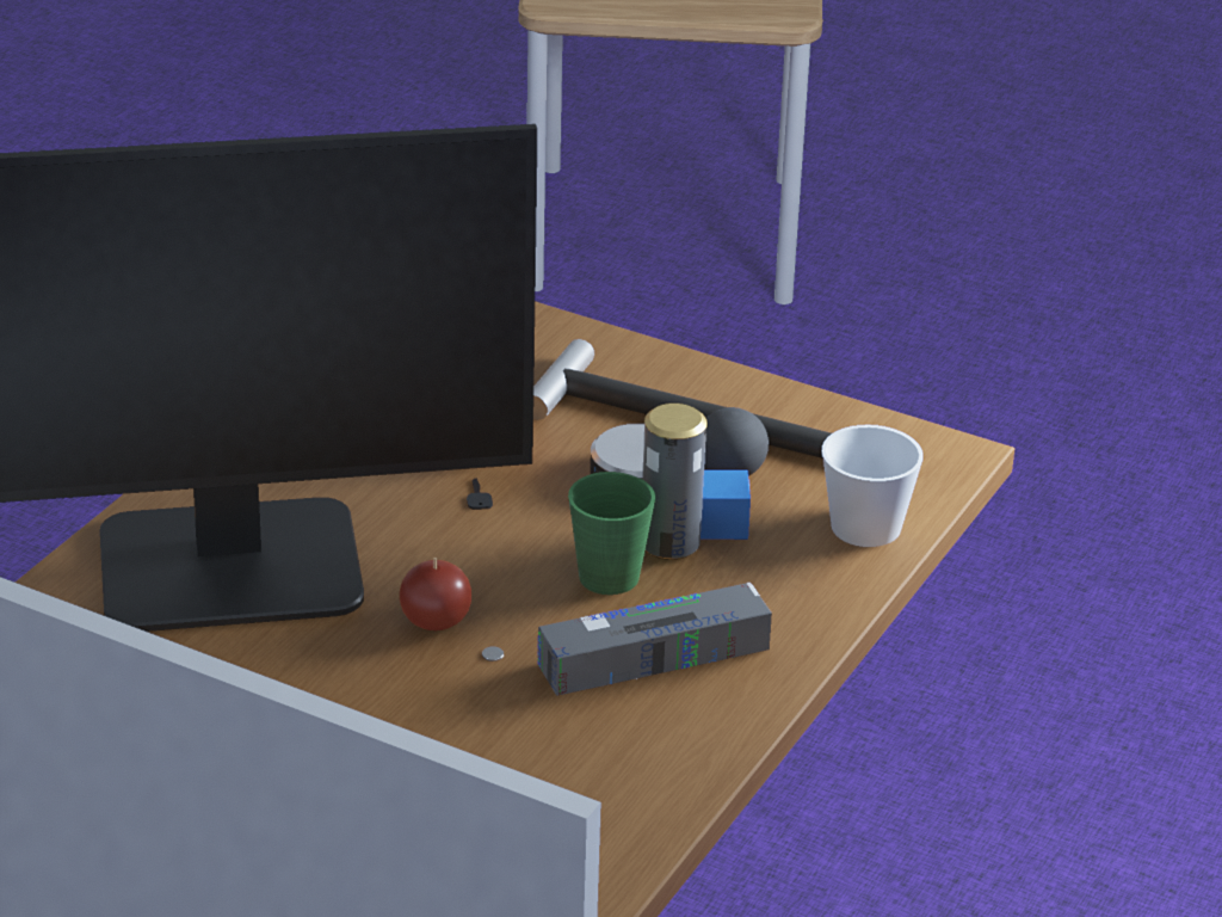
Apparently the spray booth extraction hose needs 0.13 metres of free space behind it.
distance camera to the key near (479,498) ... 2.73 metres
